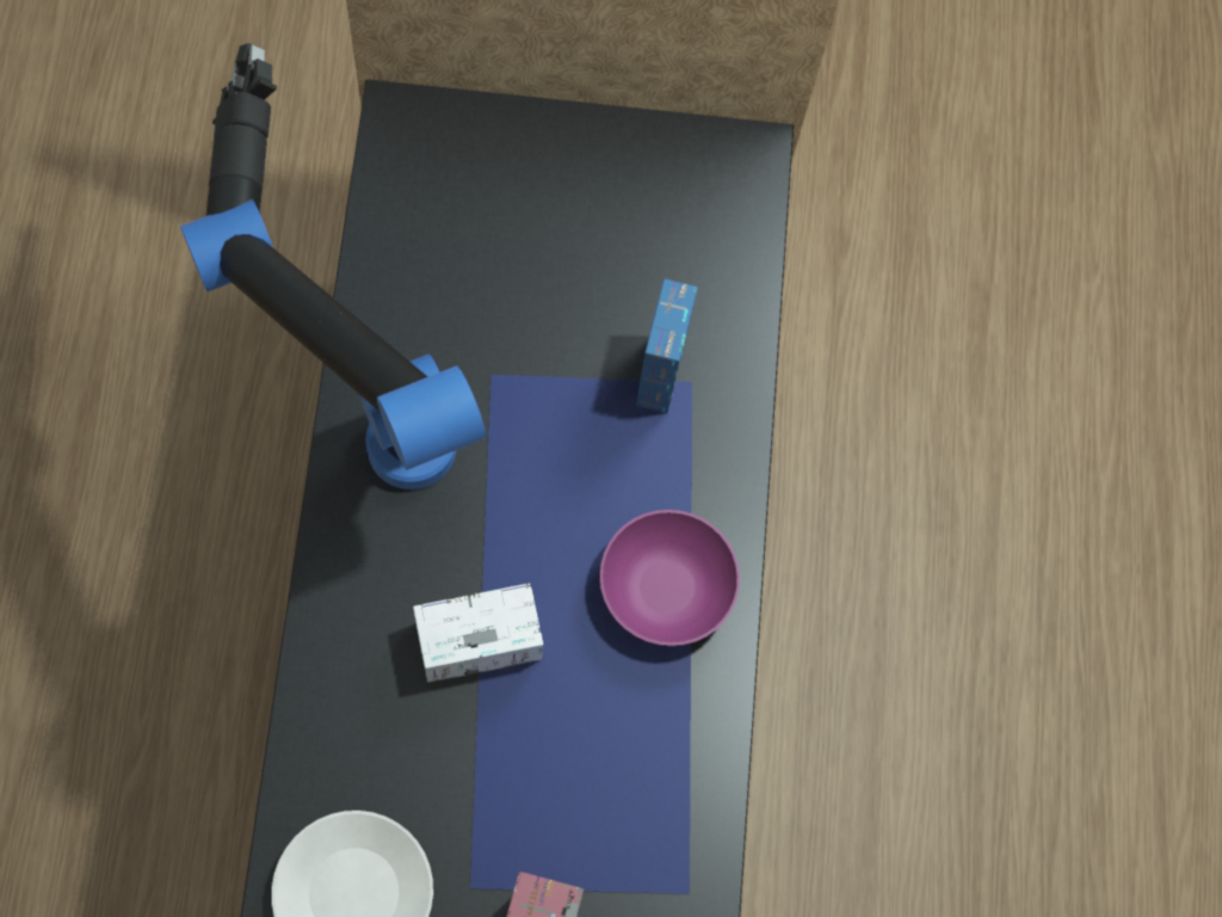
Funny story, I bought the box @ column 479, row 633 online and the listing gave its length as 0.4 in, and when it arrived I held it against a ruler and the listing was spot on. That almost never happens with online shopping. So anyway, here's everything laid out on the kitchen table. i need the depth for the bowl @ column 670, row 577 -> Looks like 7.1ft.
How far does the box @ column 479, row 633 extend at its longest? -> Roughly 0.4ft. The 0.4 in figure must have the wrong number or unit.
